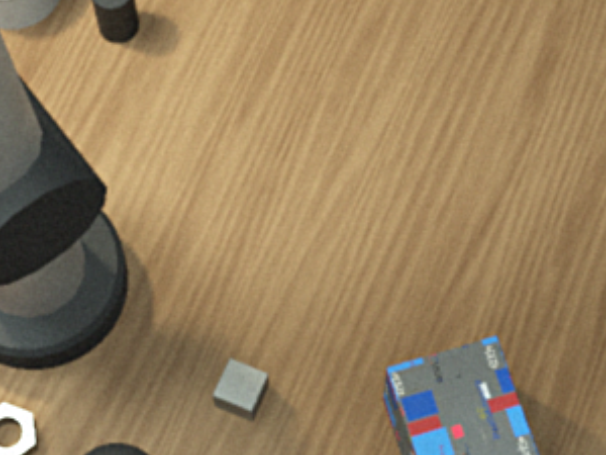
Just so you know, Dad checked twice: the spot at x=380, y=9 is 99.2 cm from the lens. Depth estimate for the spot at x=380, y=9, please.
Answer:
99.2 cm
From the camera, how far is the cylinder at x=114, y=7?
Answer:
About 94.9 cm
